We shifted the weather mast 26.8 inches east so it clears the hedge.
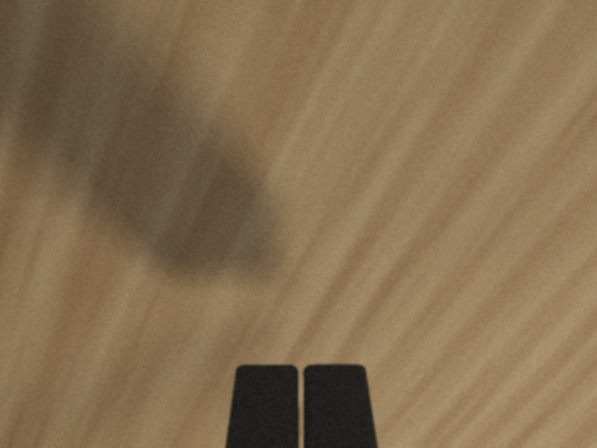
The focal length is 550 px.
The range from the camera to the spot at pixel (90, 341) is 5.7 inches.
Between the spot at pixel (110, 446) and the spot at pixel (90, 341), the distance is 1.6 inches.
